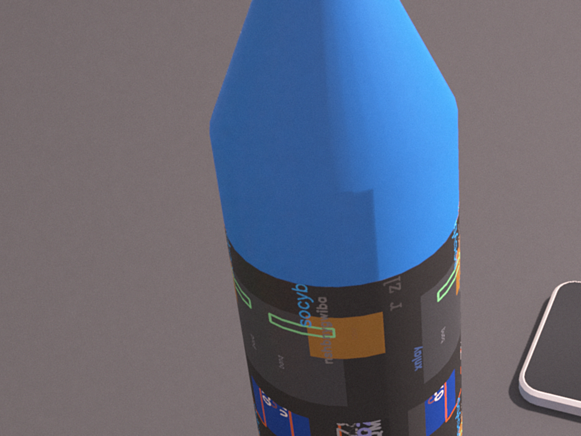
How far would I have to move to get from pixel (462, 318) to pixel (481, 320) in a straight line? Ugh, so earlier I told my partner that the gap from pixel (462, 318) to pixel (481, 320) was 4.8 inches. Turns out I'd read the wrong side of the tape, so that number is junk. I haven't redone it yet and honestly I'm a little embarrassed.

0.3 inches

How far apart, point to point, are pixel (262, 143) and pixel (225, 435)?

8.3 inches

